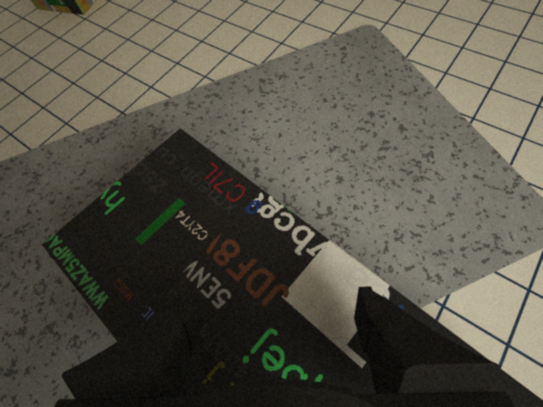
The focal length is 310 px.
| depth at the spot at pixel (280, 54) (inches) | 11.5 |
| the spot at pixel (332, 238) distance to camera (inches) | 8.2 |
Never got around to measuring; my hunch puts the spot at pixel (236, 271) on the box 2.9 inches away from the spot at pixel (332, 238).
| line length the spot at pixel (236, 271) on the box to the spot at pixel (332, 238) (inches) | 3 |
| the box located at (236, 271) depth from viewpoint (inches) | 6.3 |
